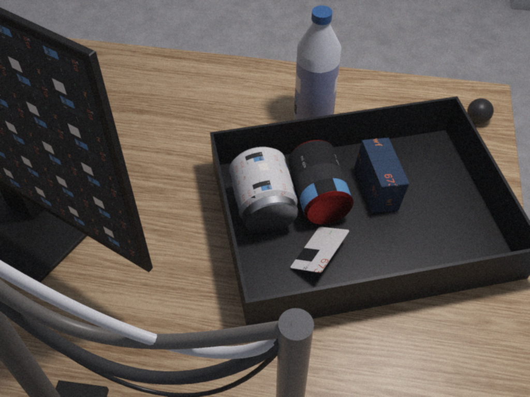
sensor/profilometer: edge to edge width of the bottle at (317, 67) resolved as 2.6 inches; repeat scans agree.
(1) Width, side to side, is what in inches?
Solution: 2.6 inches
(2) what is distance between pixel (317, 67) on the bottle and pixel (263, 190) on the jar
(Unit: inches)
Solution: 8.9 inches
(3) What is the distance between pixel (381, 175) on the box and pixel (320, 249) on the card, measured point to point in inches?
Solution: 5.6 inches
